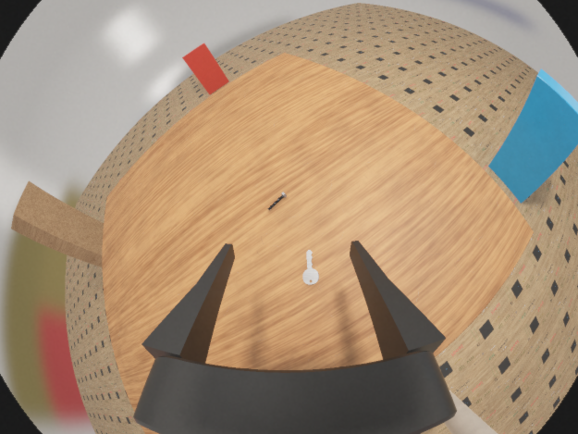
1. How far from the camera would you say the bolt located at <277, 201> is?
13.1 in
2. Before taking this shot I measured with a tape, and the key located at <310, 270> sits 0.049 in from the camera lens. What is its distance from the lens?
It looks closer to 10.8 in, so I'd double-check that 0.049 in.
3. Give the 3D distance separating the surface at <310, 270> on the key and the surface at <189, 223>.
10.6 in
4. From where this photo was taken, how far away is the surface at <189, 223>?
15.4 in
